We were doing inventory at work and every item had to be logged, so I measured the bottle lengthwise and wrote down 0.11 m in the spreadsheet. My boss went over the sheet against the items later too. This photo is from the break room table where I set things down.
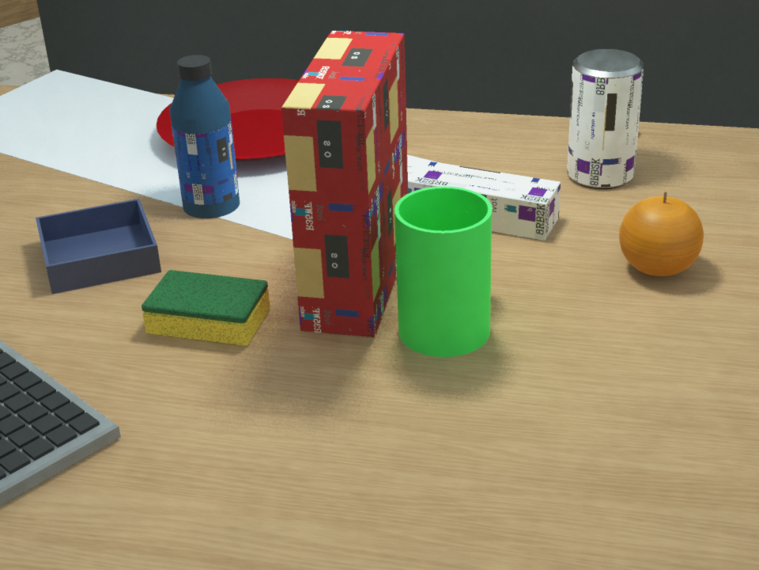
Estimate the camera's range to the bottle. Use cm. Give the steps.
True size = 11.0 cm (from the question)
Endpoints: (192, 56), (213, 217)
Apparent size = √((213 - 192)² + (217 - 56)²) = 162 px
Focal length ≈ 1210 px
Distance from the camera = focal length · true size / apparent size = 1210 · 11.0 / 162 = 82.2 cm
